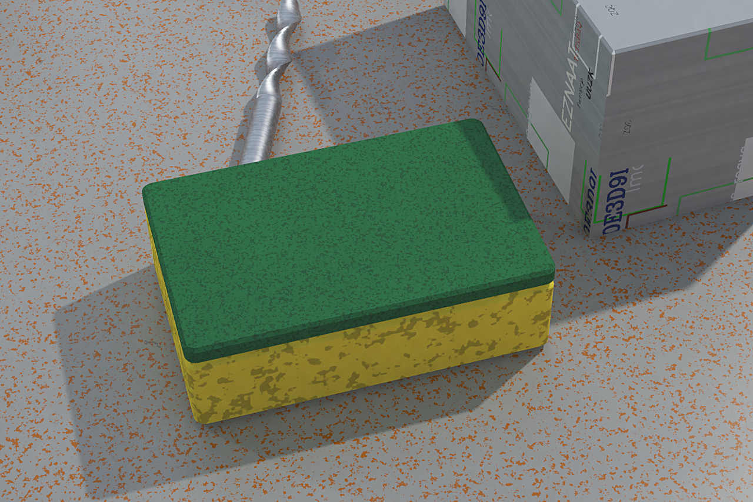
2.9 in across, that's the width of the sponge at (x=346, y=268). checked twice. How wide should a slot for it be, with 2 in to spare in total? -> It works out to 4.9 in.
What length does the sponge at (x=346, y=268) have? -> 4.2 in.
